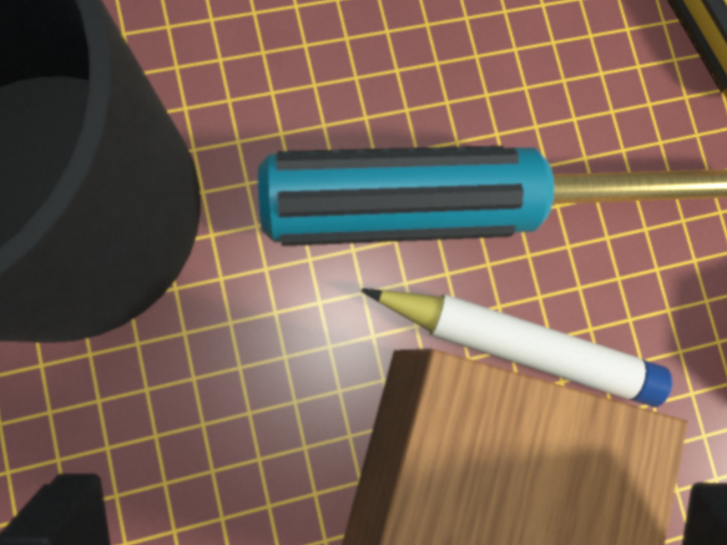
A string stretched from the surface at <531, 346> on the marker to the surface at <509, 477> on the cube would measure 5 centimeters.
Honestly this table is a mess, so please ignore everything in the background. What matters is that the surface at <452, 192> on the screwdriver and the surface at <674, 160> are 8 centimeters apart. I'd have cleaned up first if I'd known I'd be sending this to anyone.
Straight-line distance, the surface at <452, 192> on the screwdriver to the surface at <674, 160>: 8 centimeters.
